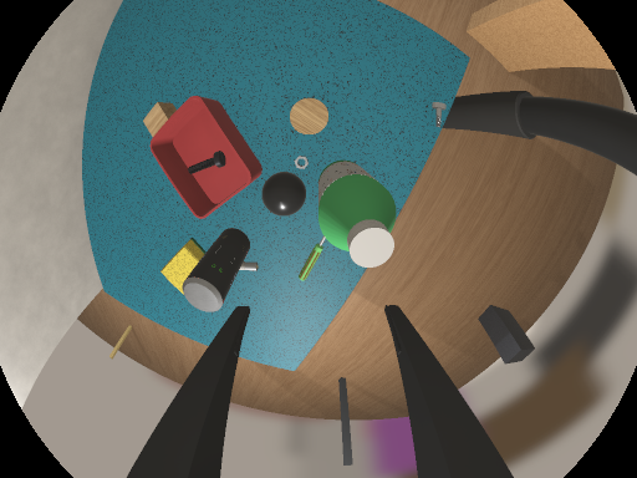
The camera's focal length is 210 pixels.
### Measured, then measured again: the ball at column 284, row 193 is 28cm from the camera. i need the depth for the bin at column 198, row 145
29.7cm.

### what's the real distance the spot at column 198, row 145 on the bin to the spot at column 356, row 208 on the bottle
29.6cm.

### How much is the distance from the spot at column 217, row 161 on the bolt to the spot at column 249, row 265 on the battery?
20.5cm.

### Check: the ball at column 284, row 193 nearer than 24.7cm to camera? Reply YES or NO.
NO.

